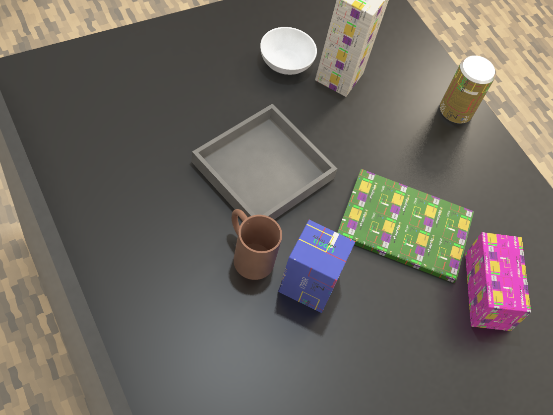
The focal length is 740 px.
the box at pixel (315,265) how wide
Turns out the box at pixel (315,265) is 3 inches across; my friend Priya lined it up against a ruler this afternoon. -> 3 inches
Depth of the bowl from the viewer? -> 56.6 inches
